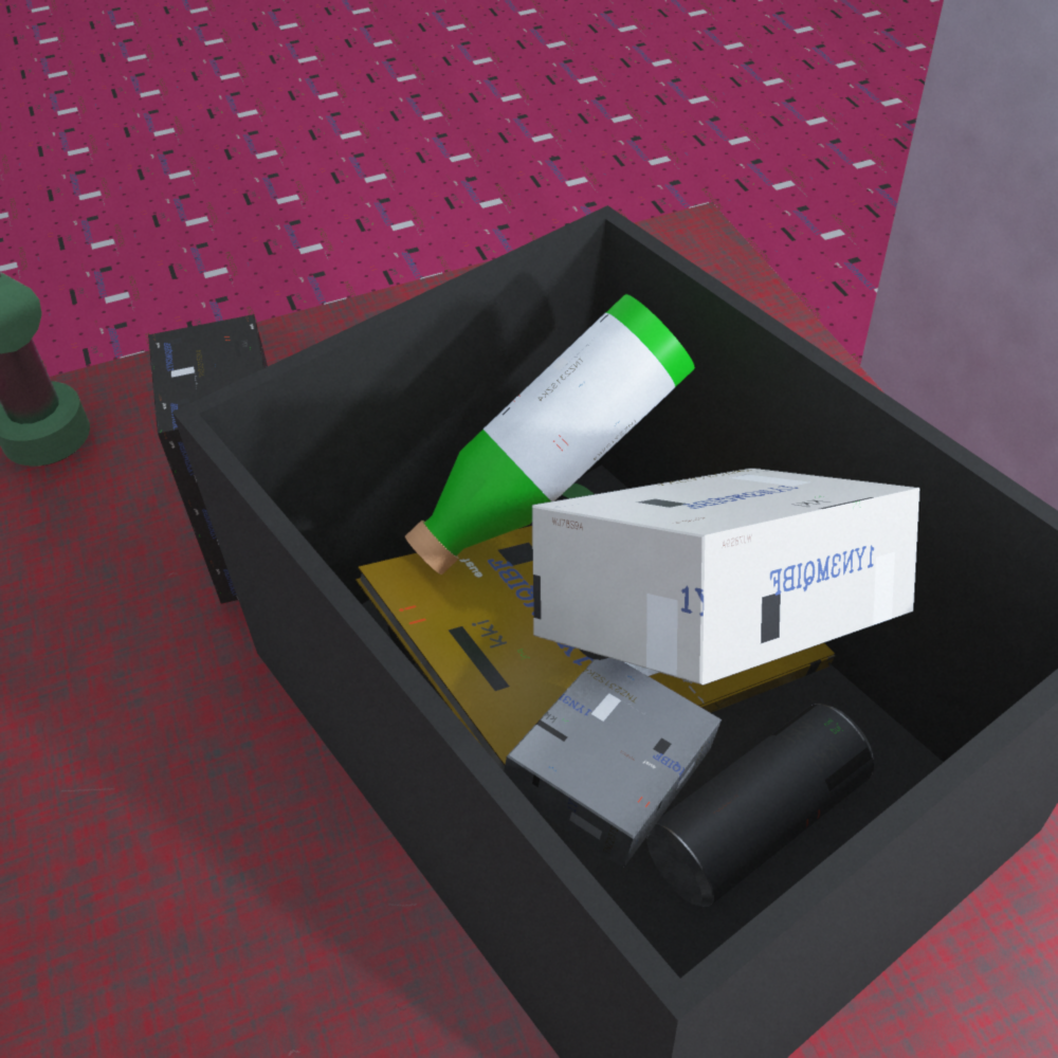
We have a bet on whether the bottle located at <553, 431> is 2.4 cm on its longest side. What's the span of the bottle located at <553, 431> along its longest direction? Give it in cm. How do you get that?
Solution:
Depth: about 64.4 cm
Opposite edges: (421, 557), (665, 326)
Size in pixels = sqrt((665 - 421)^2 + (557 - 326)^2) = 336 px
Focal length: about 1180 px
True size = depth * size in pixels / focal length = 64.4 * 336 / 1180 = 18.3 cm
